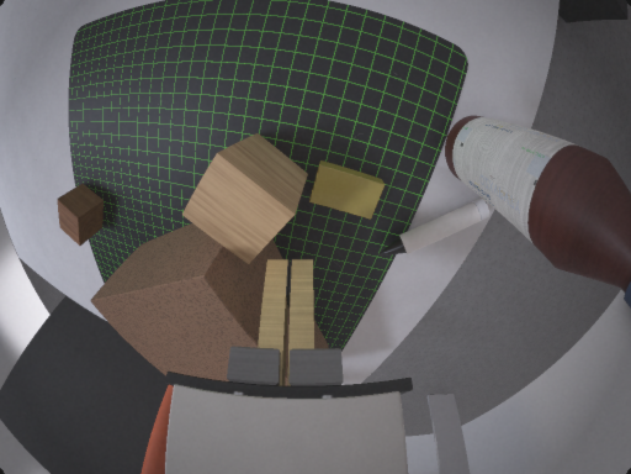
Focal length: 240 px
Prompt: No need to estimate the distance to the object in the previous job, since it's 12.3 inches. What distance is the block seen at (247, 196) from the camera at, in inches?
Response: Roughly 4.8 inches

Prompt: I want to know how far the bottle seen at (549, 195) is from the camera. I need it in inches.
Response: Roughly 2.6 inches

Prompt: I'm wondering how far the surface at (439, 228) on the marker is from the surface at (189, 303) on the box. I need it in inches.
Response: Roughly 7.7 inches

